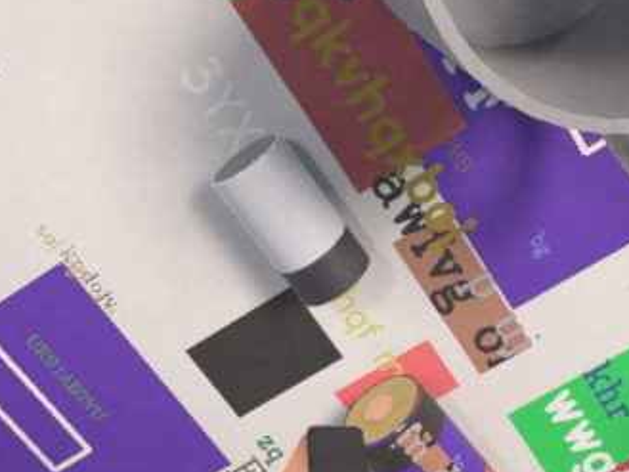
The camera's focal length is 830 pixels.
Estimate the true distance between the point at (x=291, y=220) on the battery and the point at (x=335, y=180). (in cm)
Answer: 3 cm
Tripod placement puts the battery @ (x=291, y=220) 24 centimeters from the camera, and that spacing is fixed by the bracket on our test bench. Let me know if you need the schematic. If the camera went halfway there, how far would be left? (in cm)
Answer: 12 cm
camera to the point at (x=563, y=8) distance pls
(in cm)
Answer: 24.4 cm
